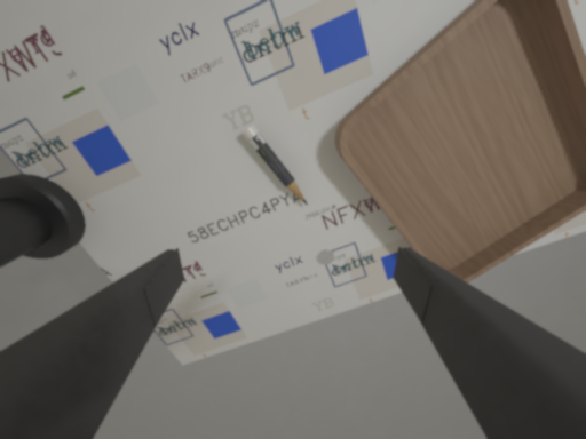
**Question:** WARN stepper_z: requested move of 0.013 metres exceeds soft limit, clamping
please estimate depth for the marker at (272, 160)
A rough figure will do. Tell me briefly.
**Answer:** 0.25 metres or so.

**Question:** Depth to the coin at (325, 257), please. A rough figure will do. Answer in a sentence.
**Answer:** Its depth is about 0.31 metres.

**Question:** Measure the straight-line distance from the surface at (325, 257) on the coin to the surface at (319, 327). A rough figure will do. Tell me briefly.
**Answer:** 1.11 metres

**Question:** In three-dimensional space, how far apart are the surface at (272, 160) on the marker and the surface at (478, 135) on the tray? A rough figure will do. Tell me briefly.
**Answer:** Looks like 0.21 metres.

